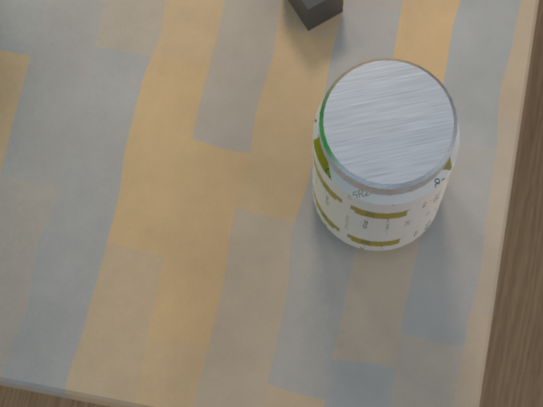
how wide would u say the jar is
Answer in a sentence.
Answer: Width-wise, the jar comes in at 71mm.
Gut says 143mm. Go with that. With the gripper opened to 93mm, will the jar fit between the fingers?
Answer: yes
